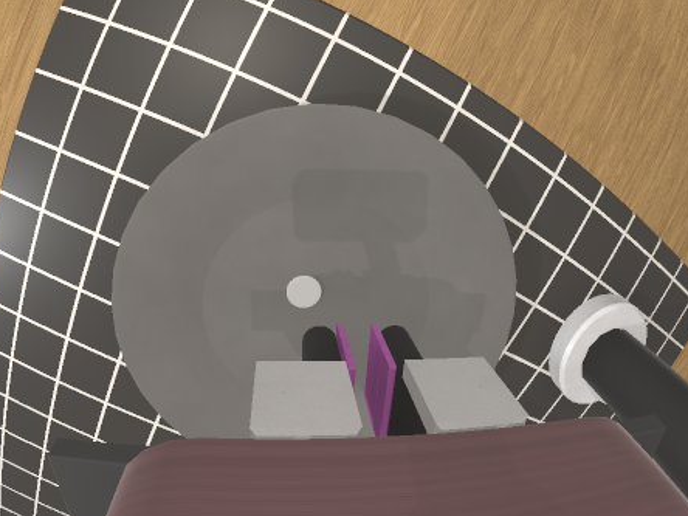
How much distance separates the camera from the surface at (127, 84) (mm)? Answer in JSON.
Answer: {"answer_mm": 227}
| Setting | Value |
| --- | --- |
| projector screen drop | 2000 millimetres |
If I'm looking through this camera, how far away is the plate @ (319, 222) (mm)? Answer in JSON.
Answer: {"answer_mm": 265}
